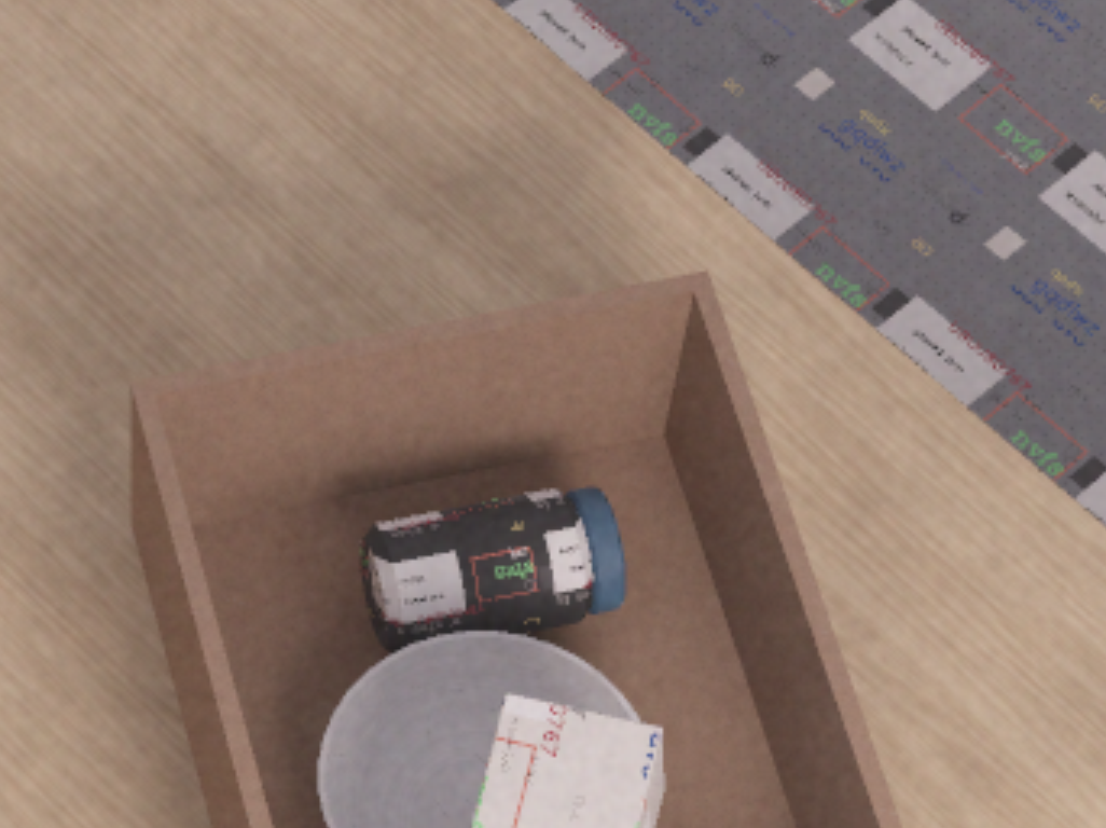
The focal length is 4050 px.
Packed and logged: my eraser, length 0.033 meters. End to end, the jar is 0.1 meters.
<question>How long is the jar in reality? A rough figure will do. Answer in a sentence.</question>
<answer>The true length of the jar, not its pixel size, is 0.1 meters.</answer>
